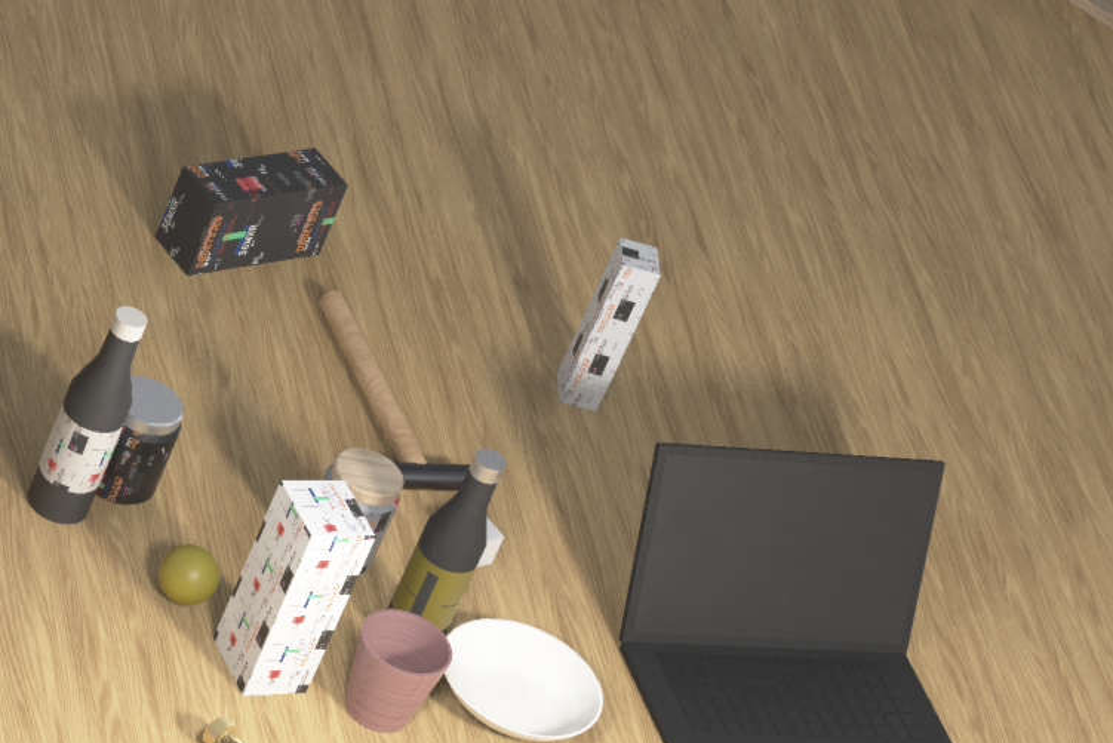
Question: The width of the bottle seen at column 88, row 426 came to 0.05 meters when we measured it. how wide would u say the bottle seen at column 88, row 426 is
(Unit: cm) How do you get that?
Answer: True size: about 5.0 cm, as given
So the width is 5.0 cm.
